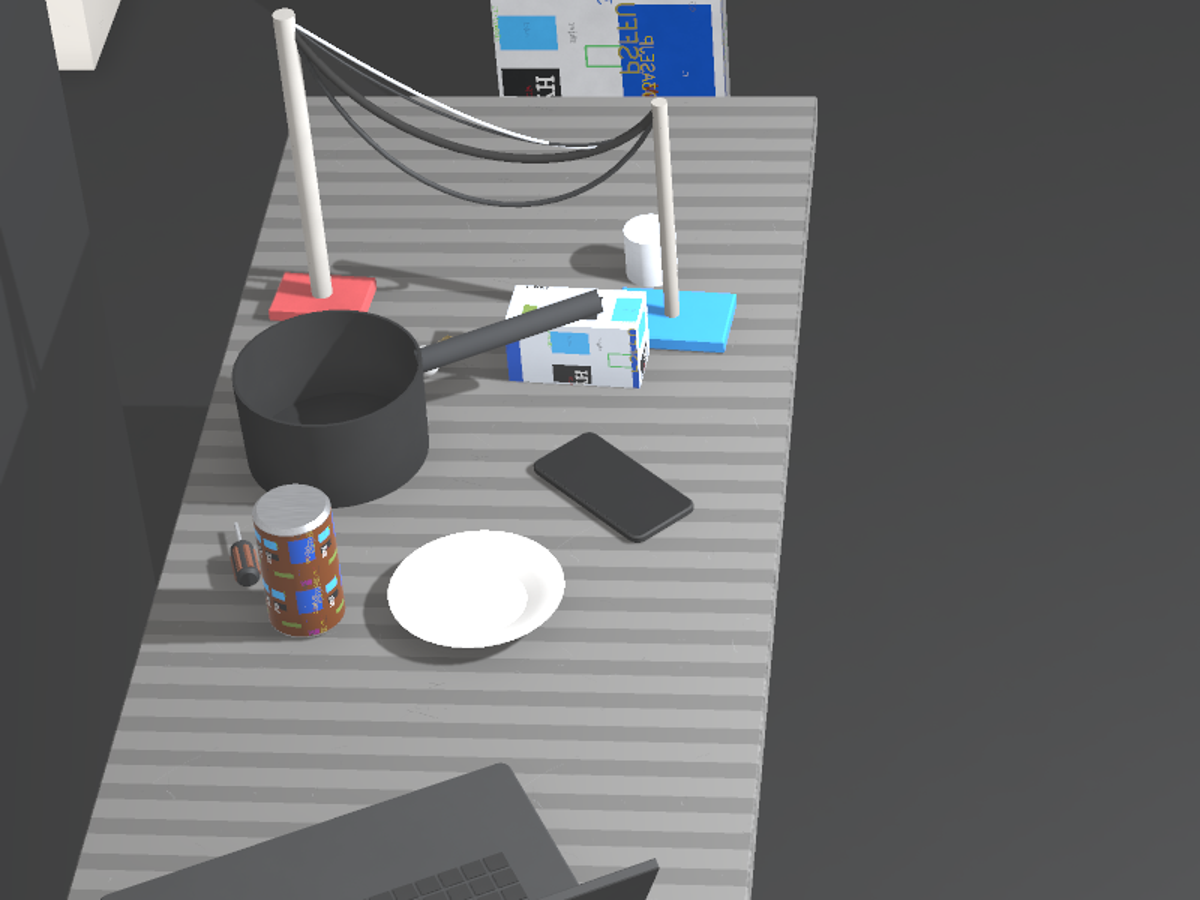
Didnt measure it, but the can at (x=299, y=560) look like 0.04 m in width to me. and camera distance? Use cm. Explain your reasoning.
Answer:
Real size ≈ 6.3 cm
Edge pixels: (262, 566), (336, 554)
Size in pixels = √((336 - 262)² + (566 - 554)²) = 75 px
Focal length ≈ 3540 px
Distance = focal length × real size / size in pixels = 3540 × 6.3 / 75 = 297.4 cm
